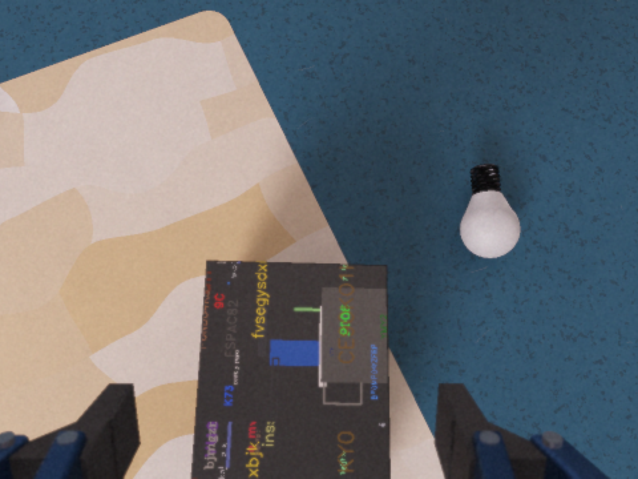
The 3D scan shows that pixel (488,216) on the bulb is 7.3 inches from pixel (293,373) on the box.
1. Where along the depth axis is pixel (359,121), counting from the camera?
around 17.3 inches
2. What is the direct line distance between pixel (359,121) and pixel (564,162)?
around 6.7 inches
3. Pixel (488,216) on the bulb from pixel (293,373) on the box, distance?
7.3 inches
